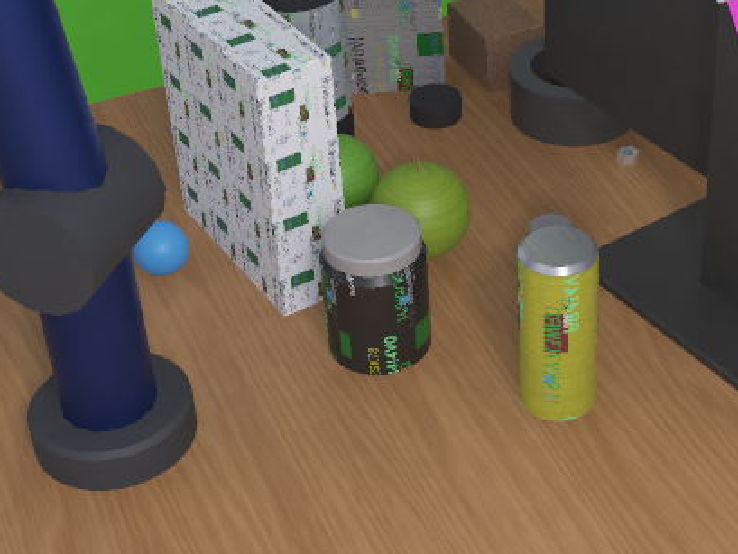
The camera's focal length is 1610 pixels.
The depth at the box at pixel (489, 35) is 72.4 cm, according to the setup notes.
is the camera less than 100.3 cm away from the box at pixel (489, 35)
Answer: yes
